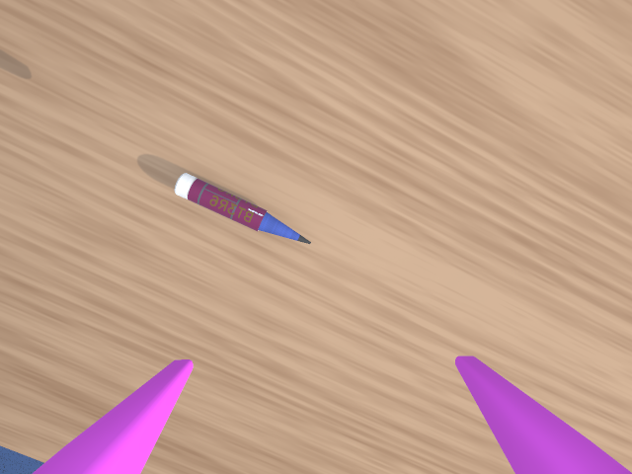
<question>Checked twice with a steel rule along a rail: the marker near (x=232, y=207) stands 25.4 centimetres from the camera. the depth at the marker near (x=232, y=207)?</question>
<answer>25.4 centimetres</answer>
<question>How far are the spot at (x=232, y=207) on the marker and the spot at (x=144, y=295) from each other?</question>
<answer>11.1 centimetres</answer>
